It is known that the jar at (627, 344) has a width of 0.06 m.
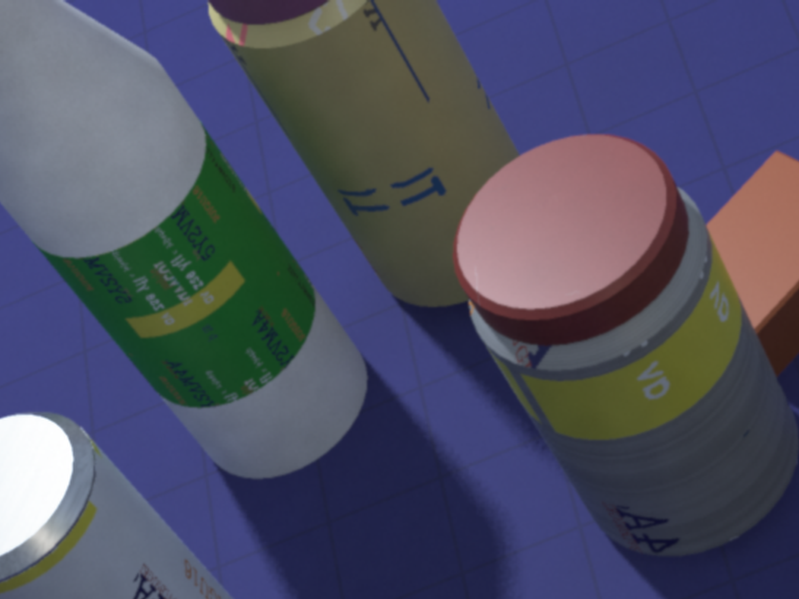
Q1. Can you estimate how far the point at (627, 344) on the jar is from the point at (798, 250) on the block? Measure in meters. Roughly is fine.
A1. 0.11 m

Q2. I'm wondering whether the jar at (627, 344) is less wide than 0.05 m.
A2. no

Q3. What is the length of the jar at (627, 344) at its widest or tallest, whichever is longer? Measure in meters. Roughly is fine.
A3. 0.12 m

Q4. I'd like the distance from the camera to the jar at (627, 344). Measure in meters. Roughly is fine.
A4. 0.54 m

